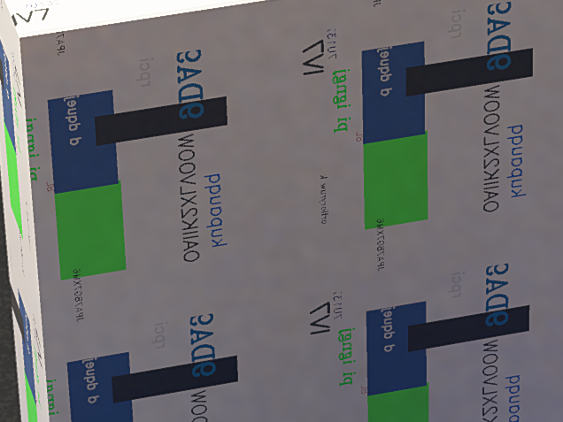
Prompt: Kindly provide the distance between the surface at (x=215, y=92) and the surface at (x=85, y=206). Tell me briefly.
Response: Estimated: 5 cm.

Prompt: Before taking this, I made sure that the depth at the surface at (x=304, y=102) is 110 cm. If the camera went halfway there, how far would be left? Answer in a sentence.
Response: That comes to 55 cm.

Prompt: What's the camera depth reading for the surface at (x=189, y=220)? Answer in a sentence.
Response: It's 111.3 cm away.

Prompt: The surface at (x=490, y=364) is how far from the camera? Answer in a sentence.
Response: The depth is 117.1 cm.

